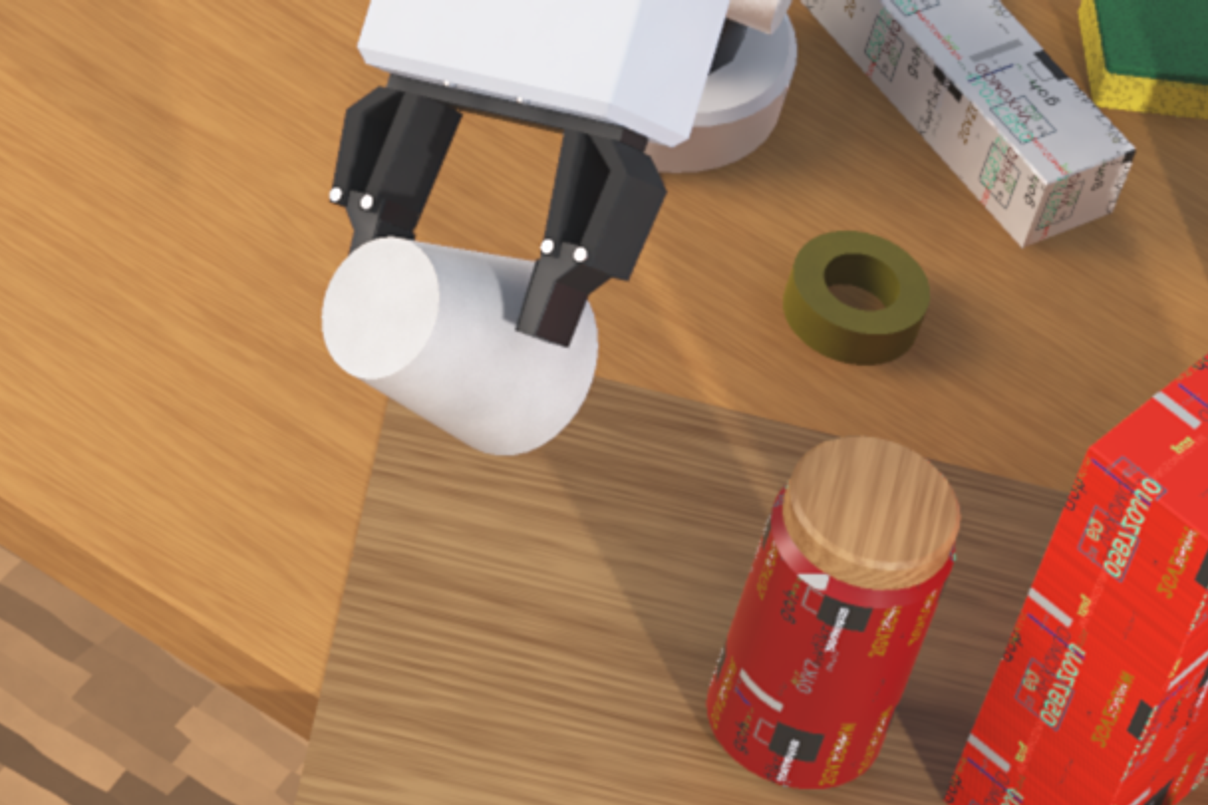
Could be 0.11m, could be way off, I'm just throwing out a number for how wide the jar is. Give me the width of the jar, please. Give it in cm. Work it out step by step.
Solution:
Depth ≈ 187.3 cm
Edges: (748, 579), (920, 646)
Size in the image = √((920 − 748)² + (646 − 579)²) = 185 px
Focal length ≈ 5150 px
Real size = depth × size in the image ÷ focal length = 187.3 × 185 ÷ 5150 = 6.7 cm
